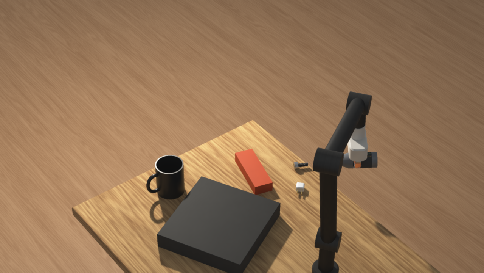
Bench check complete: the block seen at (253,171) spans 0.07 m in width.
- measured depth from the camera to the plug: 2.98 m.
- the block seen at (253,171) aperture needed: 0.07 m.
